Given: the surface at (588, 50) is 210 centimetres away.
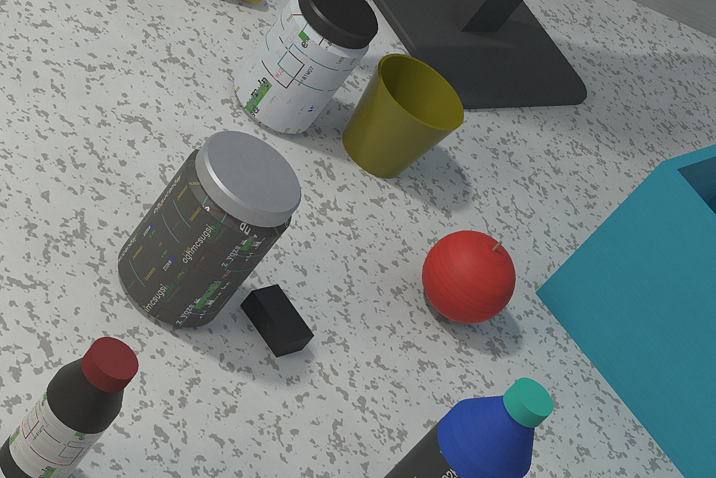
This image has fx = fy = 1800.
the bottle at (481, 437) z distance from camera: 128.9 centimetres
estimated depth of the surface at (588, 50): 210 centimetres
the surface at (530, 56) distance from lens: 198.5 centimetres
